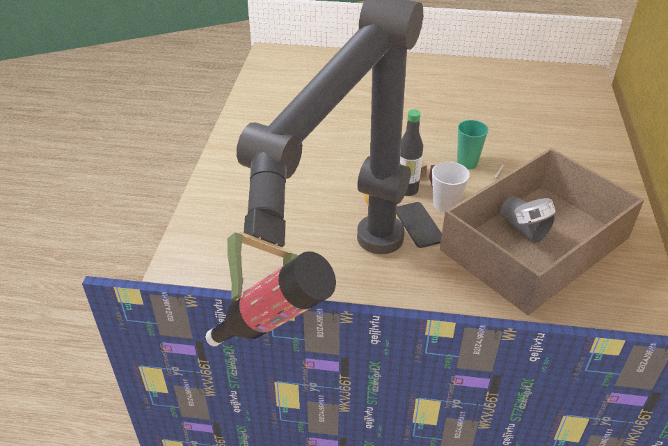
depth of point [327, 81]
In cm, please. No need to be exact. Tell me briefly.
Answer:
Estimated at 122 centimetres.
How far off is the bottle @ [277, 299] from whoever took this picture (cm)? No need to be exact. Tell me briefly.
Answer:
Roughly 100 centimetres from the viewpoint.
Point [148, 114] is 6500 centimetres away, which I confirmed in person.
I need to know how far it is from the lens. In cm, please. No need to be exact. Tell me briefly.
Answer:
Roughly 334 centimetres. The 6500 centimetres figure must have the wrong number or unit.
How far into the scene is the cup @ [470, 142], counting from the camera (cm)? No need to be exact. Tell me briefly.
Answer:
175 centimetres, roughly.
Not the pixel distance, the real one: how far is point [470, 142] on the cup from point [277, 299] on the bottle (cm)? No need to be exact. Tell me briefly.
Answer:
Around 93 centimetres, point to point.
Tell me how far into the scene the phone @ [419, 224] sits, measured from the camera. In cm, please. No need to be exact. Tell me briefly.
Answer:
Around 165 centimetres.
